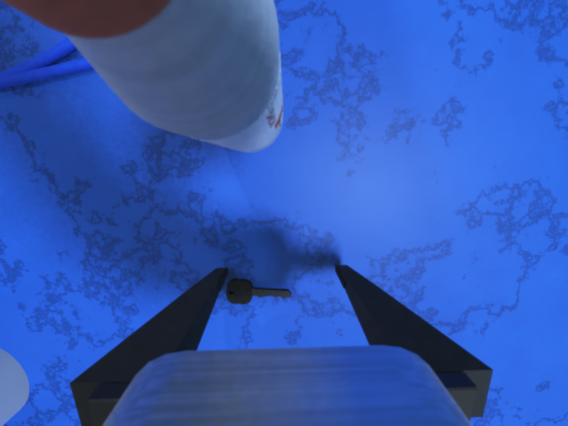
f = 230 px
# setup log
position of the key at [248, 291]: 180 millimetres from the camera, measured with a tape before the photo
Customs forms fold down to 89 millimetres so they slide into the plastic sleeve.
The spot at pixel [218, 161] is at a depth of 164 millimetres.
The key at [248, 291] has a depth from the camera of 180 millimetres.
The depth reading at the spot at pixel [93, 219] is 173 millimetres.
